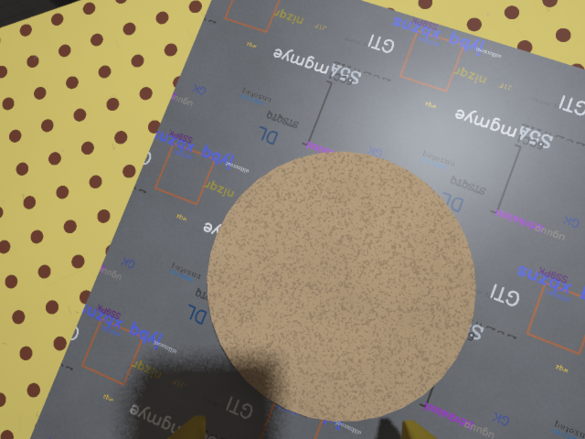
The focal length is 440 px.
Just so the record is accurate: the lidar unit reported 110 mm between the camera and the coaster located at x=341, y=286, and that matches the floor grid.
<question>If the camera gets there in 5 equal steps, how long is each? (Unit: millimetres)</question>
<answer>22 mm</answer>
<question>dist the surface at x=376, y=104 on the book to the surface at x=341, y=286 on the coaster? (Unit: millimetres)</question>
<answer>Around 49 mm</answer>
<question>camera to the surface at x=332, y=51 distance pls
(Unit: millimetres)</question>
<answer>Around 119 mm</answer>
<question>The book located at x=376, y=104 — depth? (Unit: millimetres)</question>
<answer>Around 117 mm</answer>
